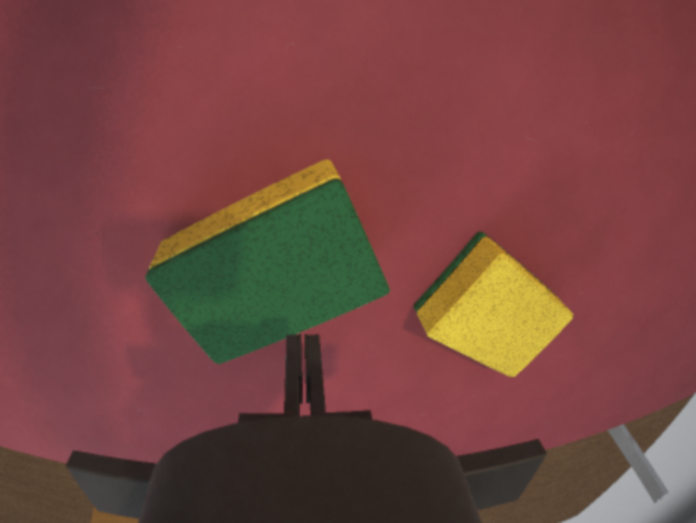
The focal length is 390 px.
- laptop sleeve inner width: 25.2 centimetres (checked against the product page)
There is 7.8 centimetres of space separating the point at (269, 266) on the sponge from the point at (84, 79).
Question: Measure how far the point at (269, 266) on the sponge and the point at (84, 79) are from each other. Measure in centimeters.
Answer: 7.8

